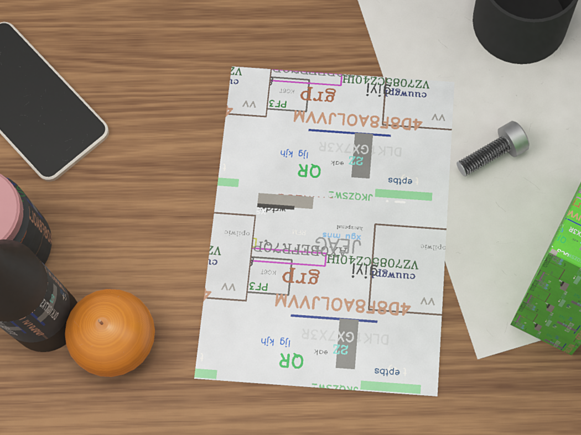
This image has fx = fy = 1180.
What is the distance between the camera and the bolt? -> approximately 107 cm
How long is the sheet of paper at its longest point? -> approximately 29.5 cm
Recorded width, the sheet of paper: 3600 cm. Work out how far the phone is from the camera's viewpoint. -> approximately 109.1 cm
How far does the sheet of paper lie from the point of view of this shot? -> approximately 106.3 cm
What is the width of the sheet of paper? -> Roughly 20.9 cm. The 3600 cm figure must have the wrong number or unit.
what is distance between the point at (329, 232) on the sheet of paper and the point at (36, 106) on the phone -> approximately 29.6 cm
